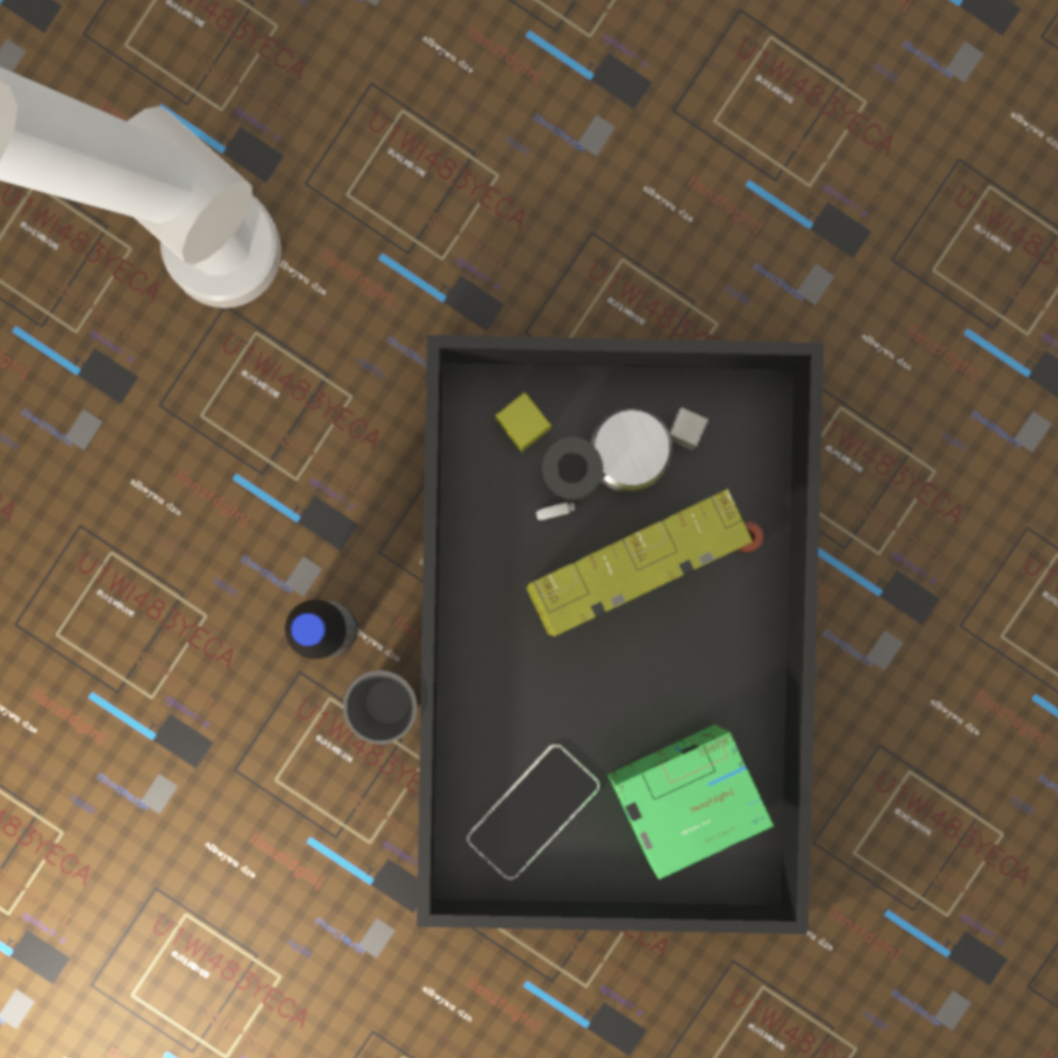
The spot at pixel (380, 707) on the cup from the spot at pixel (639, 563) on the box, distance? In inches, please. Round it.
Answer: 13 inches.
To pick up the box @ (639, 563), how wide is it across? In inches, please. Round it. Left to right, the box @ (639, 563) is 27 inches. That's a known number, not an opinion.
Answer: Roughly 2 inches. The 27 inches figure must have the wrong number or unit.
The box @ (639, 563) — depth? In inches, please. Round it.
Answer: 45 inches.
